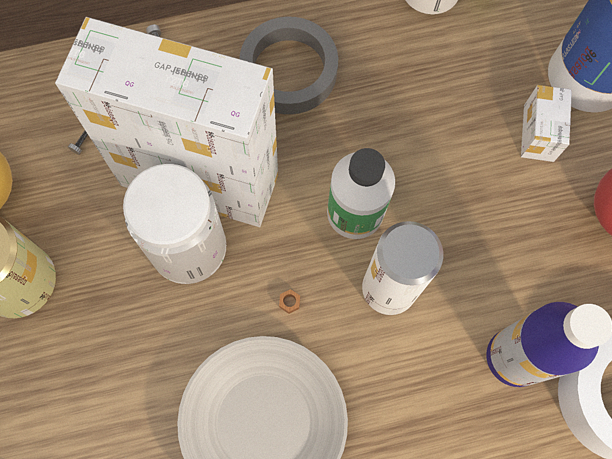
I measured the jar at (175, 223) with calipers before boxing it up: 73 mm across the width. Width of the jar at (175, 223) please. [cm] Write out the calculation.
Physical size ≈ 7.3 cm, as given
So the width is 7.3 cm.
